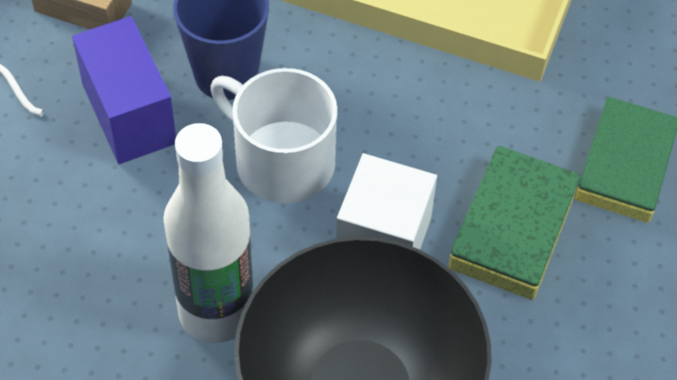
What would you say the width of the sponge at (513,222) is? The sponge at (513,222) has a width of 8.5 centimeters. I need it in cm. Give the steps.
Physical size ≈ 8.5 cm (given)
So the width is 8.5 cm.
